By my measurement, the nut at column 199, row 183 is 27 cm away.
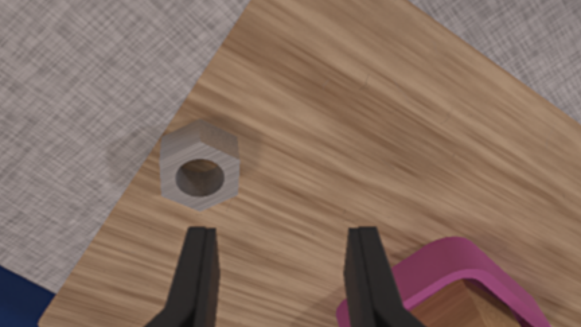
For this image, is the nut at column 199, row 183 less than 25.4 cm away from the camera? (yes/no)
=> No.
